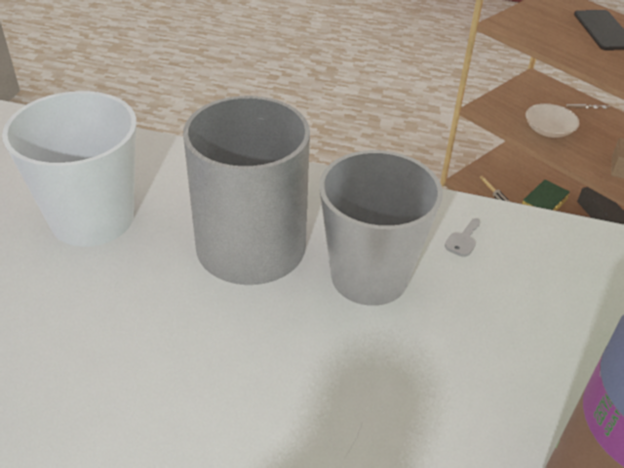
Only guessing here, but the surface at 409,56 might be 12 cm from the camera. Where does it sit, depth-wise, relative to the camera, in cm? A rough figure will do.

216 cm

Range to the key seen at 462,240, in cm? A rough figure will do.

52 cm

